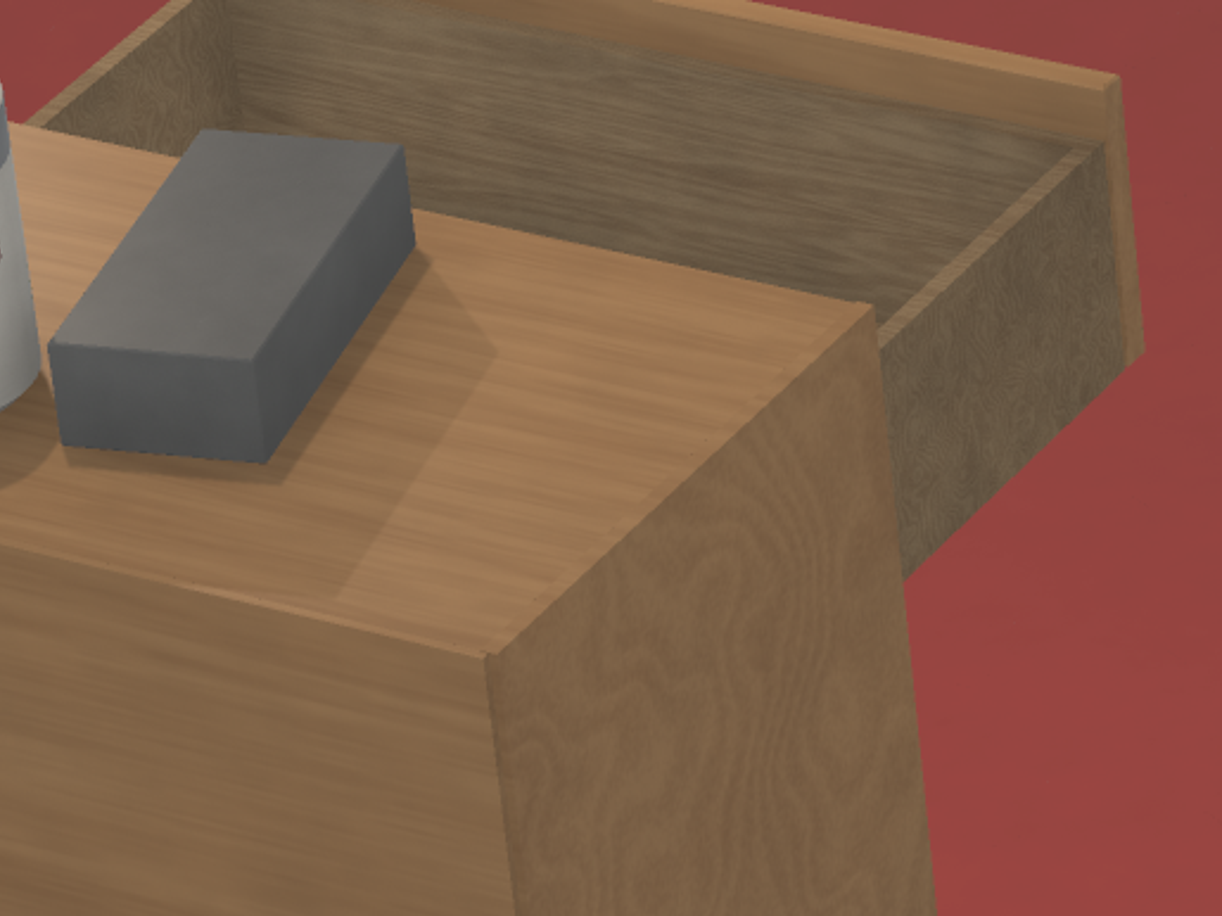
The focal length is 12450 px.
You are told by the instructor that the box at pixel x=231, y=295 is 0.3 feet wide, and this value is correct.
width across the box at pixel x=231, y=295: 0.3 feet
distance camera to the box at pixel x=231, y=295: 14.7 feet
